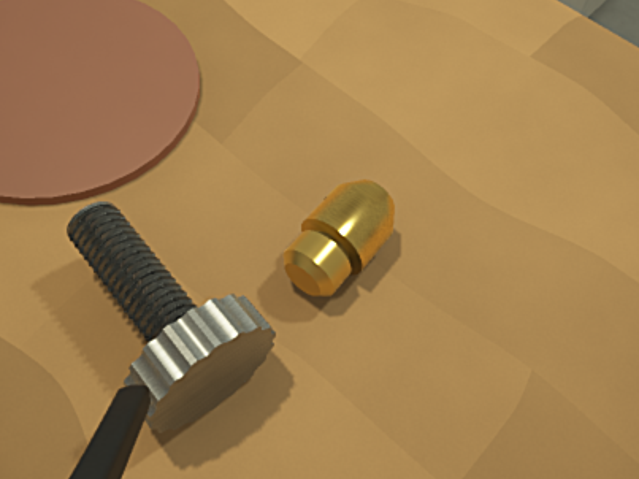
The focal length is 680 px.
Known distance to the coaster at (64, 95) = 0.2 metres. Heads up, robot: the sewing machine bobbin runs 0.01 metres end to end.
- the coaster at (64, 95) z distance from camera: 0.2 metres.
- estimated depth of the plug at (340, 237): 0.164 metres.
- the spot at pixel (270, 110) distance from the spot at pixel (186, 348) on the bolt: 0.095 metres.
